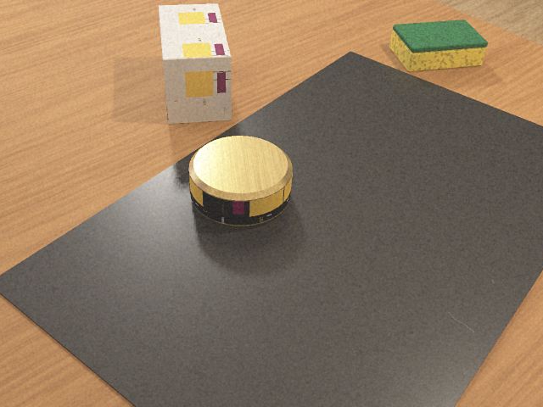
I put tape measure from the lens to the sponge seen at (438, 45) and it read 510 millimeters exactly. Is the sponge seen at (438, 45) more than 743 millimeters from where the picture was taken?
No
